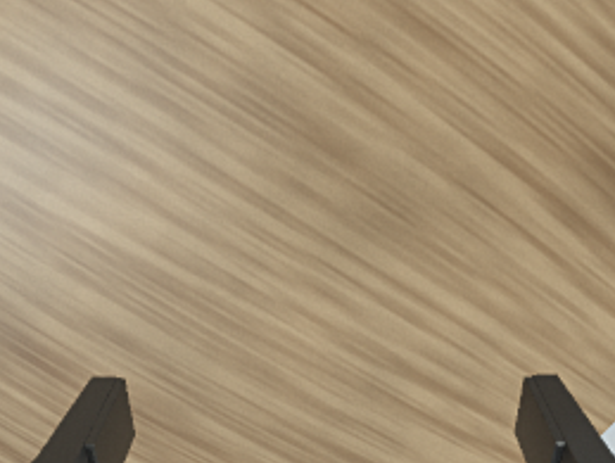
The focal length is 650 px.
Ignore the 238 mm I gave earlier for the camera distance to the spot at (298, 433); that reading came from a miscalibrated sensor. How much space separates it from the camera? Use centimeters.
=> Somewhere near 19.7 cm.
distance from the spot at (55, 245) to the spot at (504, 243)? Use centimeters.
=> Close to 12.5 cm.
